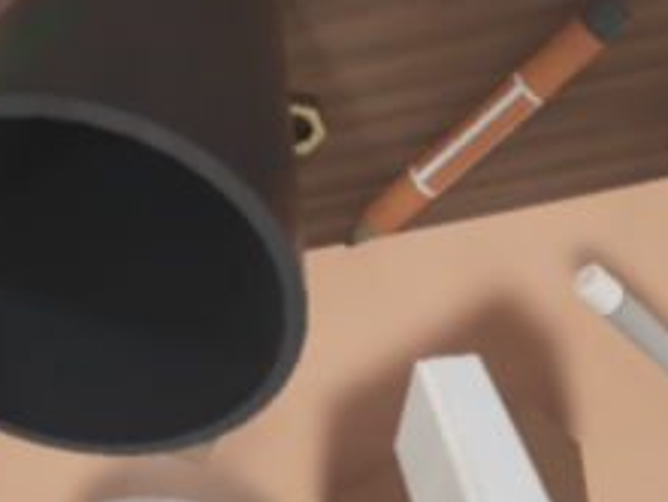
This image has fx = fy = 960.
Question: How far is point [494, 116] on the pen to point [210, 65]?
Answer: 10.6 centimetres

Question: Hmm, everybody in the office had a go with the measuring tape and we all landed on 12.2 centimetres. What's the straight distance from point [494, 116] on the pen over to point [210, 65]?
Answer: 12.2 centimetres

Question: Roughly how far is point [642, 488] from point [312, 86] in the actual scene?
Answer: 23 centimetres

